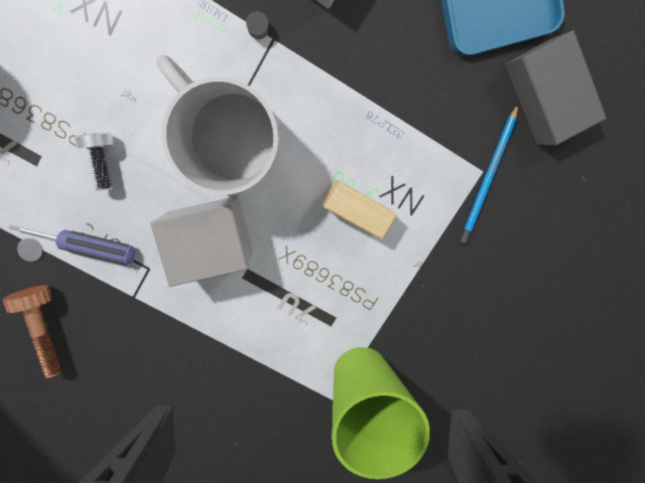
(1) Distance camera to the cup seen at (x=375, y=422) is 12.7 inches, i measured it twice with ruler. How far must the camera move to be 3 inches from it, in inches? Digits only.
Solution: 9.7
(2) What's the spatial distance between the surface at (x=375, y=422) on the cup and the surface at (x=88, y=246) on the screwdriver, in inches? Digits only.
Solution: 8.8
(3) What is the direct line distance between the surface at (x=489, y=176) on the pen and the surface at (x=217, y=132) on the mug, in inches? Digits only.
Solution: 7.2
